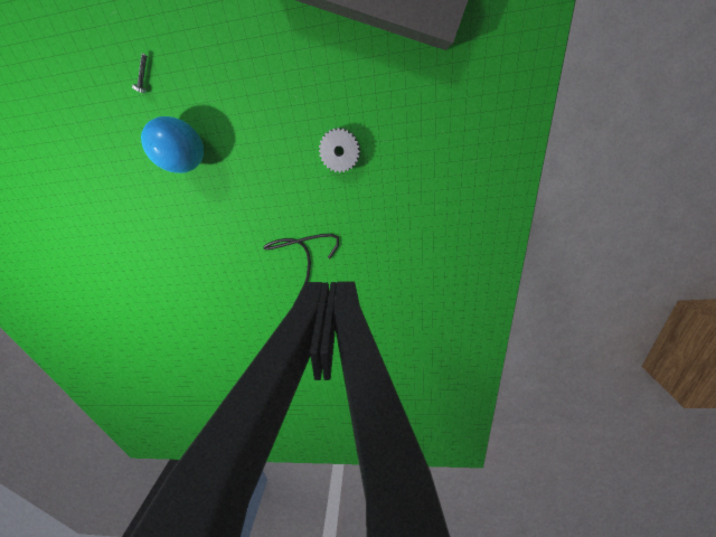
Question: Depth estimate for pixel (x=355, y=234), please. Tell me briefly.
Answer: Close to 36 cm.

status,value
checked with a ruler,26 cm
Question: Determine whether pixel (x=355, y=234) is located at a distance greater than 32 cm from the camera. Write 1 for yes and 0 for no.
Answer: 0

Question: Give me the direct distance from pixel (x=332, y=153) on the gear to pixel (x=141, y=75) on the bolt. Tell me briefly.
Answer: Straight line: 15 cm.

